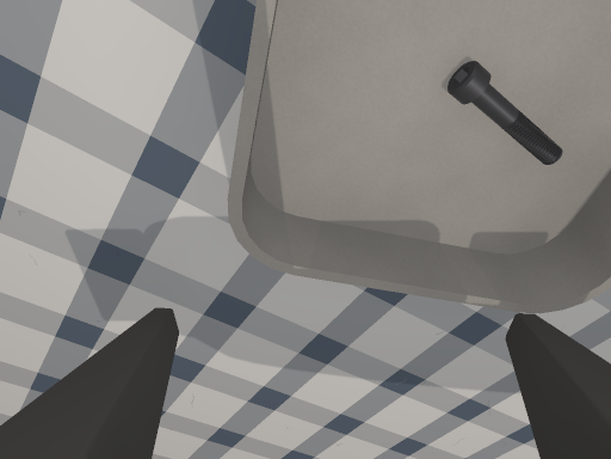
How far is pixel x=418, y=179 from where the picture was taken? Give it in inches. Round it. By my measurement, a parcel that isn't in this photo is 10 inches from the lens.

5

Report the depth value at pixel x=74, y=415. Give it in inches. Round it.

3

